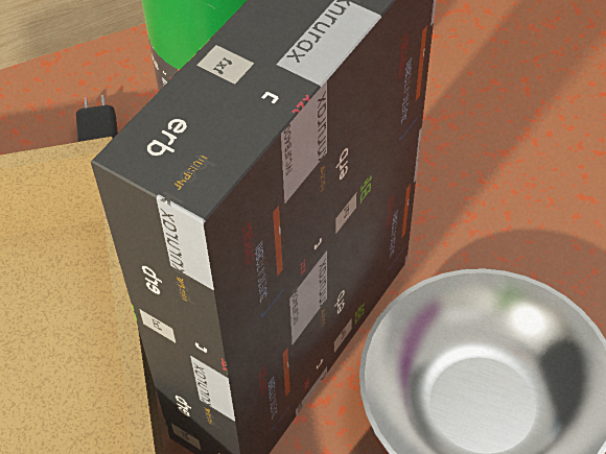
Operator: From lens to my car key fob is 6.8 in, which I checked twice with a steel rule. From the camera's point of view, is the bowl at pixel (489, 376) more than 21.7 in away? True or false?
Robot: true
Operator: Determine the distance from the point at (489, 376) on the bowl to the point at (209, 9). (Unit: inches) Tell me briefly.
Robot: About 11.2 in, straight-line.
